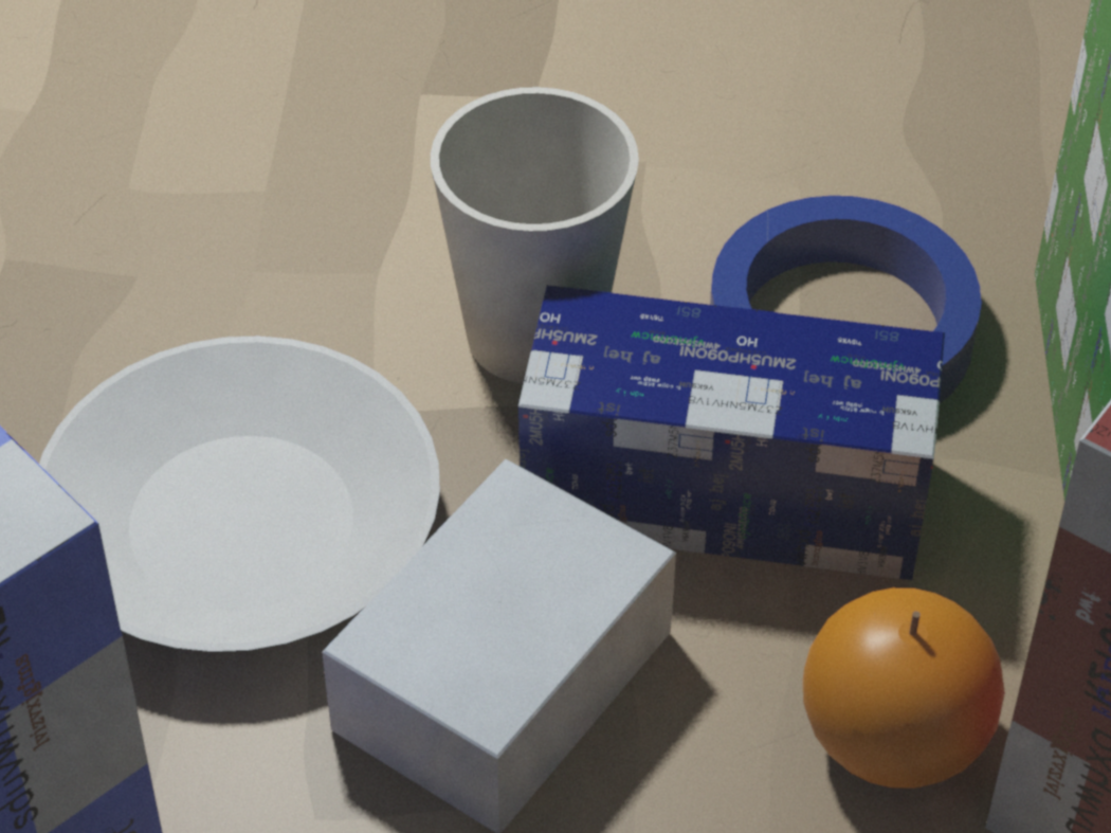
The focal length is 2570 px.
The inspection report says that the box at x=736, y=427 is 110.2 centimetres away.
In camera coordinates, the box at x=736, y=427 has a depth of 110.2 centimetres.
